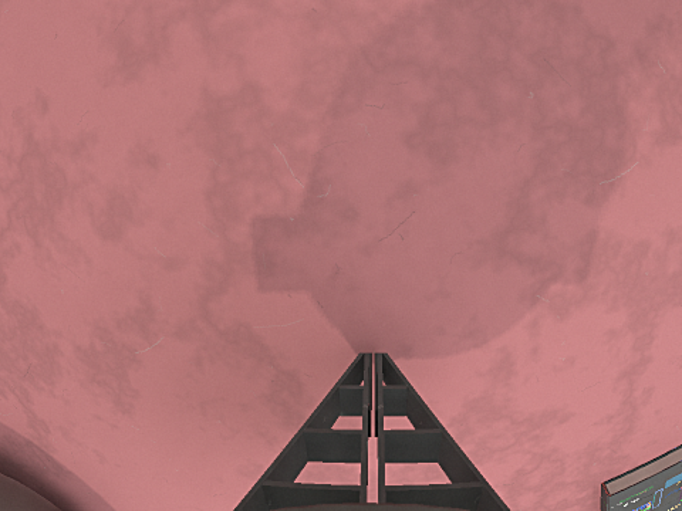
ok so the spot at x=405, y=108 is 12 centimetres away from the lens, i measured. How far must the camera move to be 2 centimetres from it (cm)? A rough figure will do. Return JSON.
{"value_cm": 10}
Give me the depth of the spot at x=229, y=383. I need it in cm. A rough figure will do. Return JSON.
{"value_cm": 16}
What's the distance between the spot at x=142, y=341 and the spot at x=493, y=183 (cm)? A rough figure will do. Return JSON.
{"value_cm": 14}
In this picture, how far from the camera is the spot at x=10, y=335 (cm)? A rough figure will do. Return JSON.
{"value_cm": 16}
